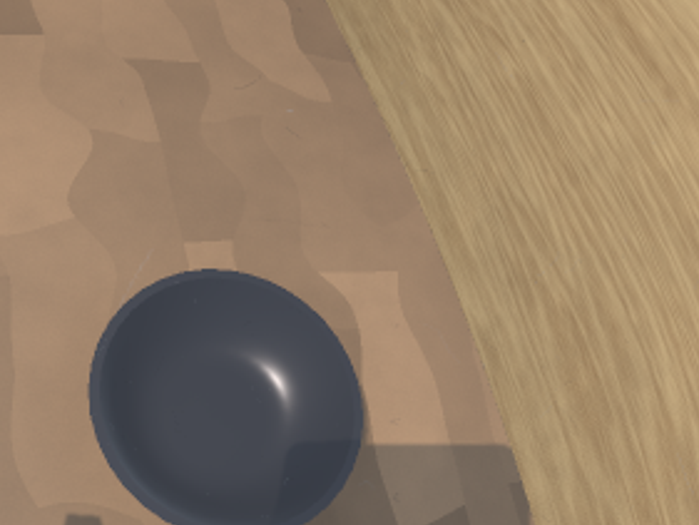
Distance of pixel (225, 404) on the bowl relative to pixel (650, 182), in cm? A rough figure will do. 40
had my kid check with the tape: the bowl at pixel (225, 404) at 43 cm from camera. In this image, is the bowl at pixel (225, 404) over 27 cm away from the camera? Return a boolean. true
